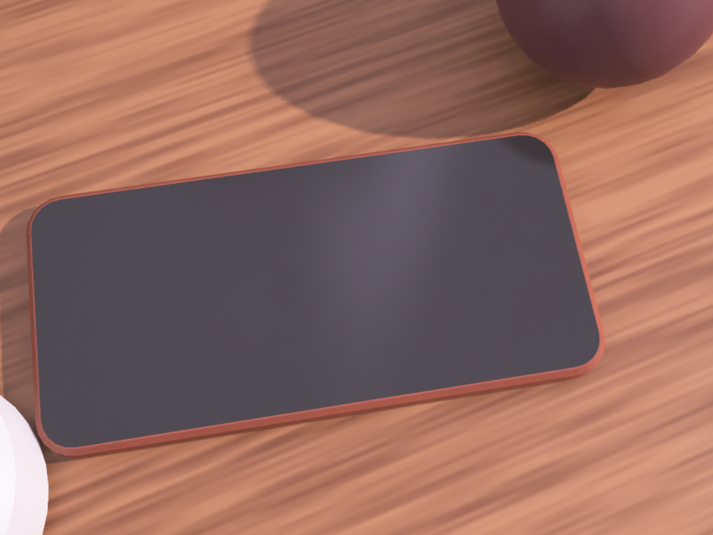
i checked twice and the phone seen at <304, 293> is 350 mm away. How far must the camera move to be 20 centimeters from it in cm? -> 15 centimeters
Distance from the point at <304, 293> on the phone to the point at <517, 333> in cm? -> 8 centimeters
